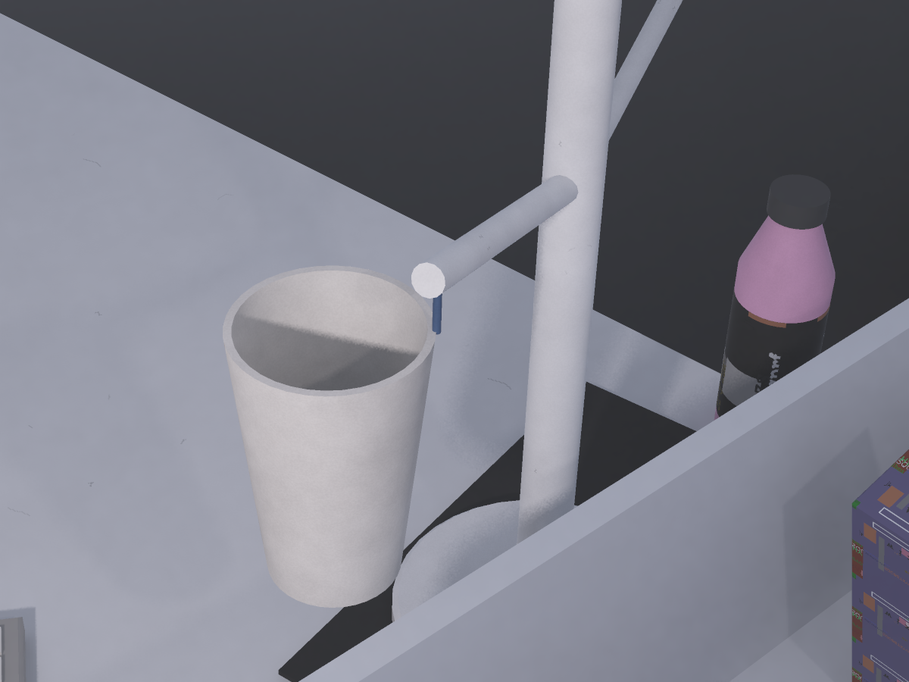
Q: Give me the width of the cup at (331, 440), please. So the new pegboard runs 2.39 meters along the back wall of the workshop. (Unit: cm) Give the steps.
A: Depth ≈ 63.6 cm
Edge pixels: (245, 452), (422, 418)
Size in the image = √((422 - 245)² + (452 - 418)²) = 180 px
Focal length ≈ 1810 px
Real size = depth × size in the image / focal length = 63.6 × 180 / 1810 = 6.3 cm
